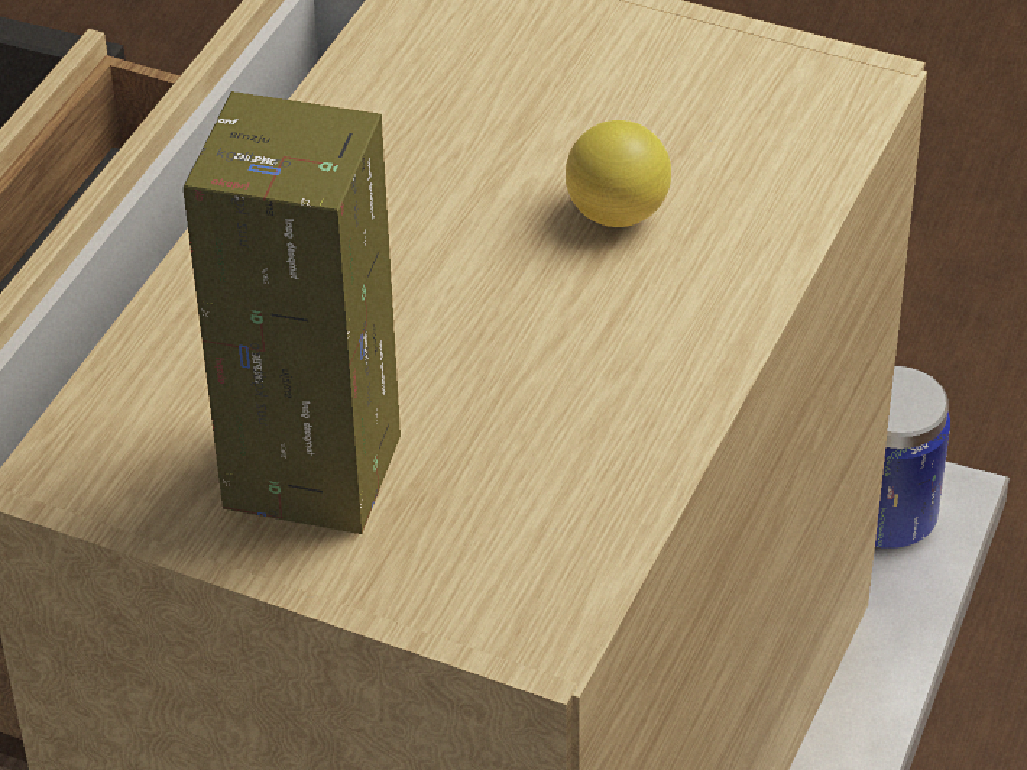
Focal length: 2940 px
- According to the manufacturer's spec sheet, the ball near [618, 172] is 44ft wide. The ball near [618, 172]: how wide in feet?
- 44ft can't be right. It looks like about 0.2ft.
